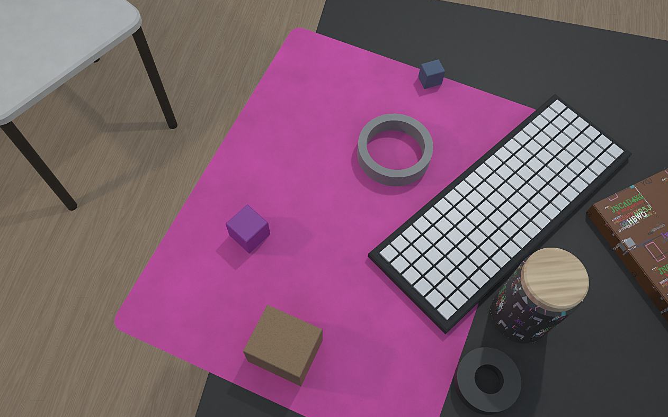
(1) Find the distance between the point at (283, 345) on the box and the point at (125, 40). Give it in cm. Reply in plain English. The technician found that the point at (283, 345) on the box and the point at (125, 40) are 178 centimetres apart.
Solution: Straight line: 178 cm.
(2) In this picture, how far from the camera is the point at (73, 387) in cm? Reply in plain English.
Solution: The depth is 163.7 cm.
